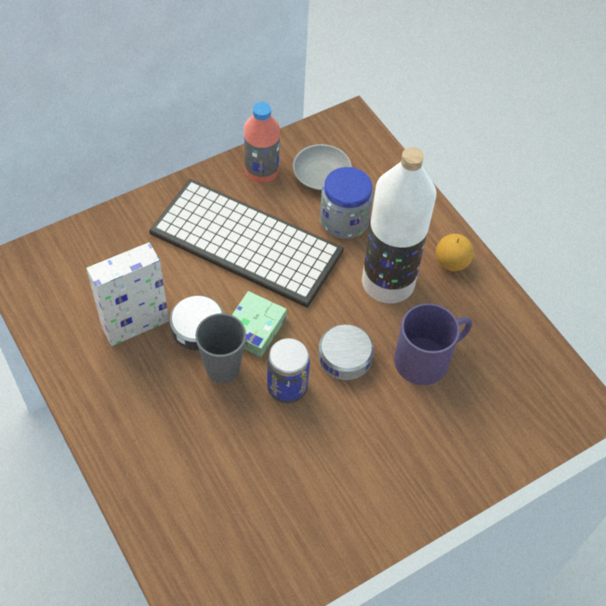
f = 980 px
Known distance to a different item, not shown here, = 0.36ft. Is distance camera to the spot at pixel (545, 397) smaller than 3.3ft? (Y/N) N
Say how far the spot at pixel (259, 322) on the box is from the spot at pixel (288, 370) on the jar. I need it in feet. A string stretched from the spot at pixel (259, 322) on the box to the spot at pixel (288, 370) on the jar would measure 0.5ft.
